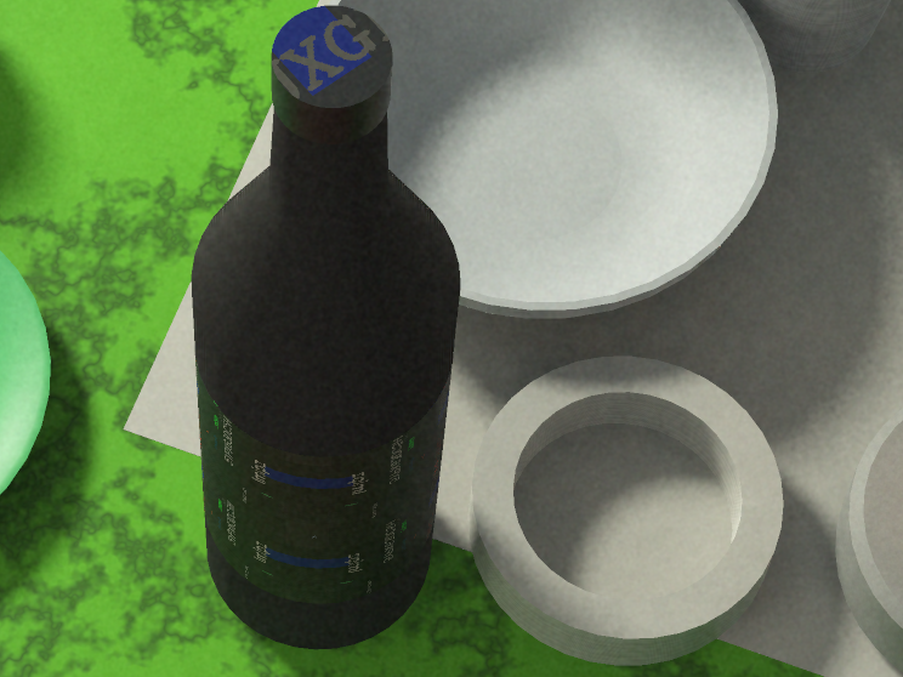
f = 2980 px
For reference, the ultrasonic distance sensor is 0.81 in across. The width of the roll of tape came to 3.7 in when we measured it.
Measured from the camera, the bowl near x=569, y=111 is 38.8 in away.
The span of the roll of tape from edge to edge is 3.7 in.
